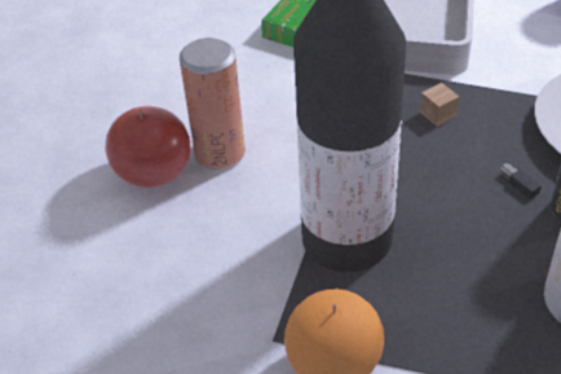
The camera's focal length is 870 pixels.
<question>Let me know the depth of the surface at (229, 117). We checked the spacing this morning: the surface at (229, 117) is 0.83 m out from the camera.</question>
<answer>Depth: 0.83 m.</answer>
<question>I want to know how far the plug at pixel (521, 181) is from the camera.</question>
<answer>0.827 m from the camera.</answer>
